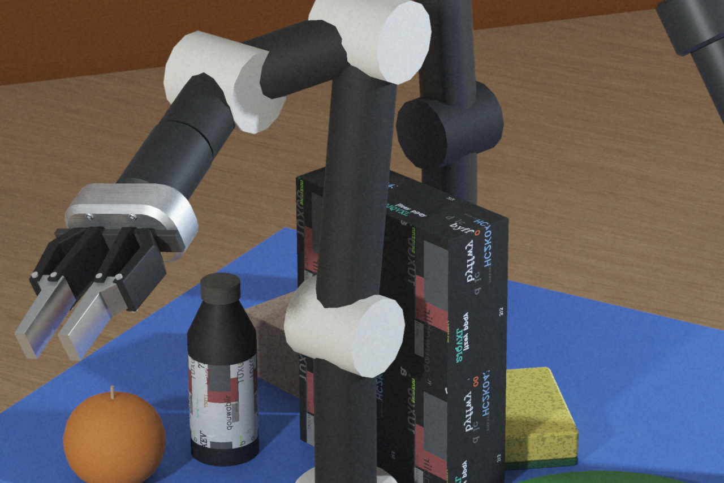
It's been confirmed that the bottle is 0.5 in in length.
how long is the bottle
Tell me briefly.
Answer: I think there's been a mix-up: it looks like 0.5 feet, not 0.5 in.
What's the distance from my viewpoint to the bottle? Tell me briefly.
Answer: Looks like 7.3 feet.
